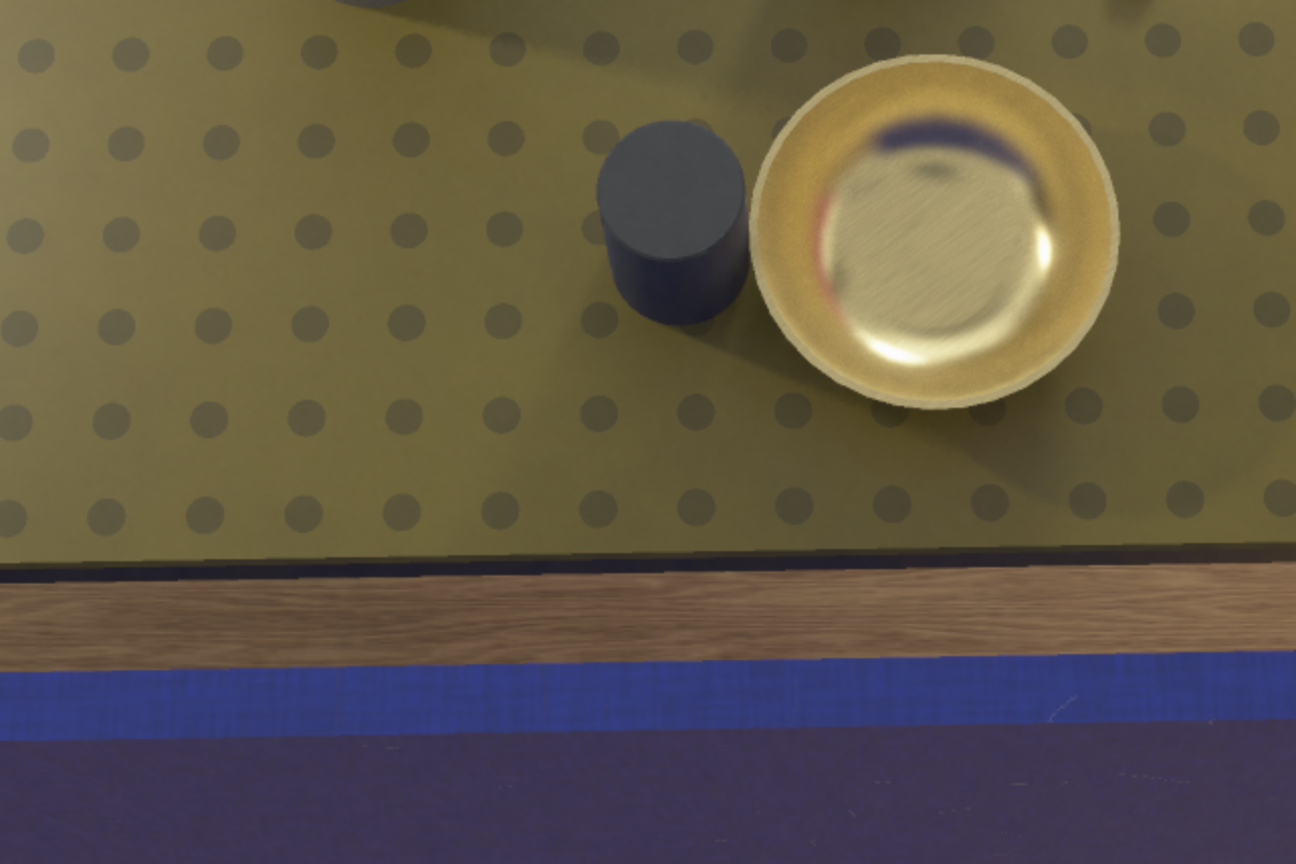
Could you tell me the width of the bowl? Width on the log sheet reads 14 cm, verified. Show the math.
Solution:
Physical size = 14.0 cm (your figure)
Answer: 14.0 cm
